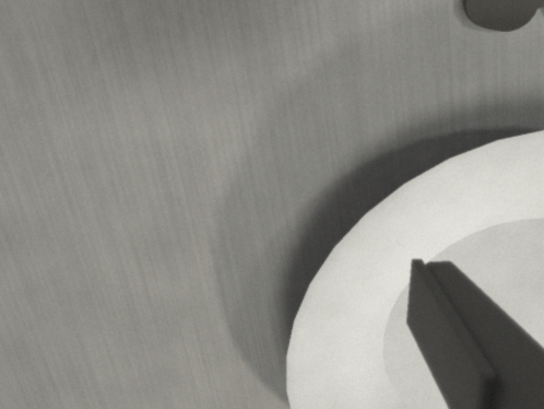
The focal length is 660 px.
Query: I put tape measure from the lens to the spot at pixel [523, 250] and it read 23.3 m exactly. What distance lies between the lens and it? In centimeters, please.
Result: Roughly 23.3 cm. The 23.3 m figure must have the wrong number or unit.
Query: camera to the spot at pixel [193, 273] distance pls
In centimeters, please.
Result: Roughly 22.9 cm.
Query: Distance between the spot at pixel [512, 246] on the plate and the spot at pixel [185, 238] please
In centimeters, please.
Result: Roughly 11.2 cm.
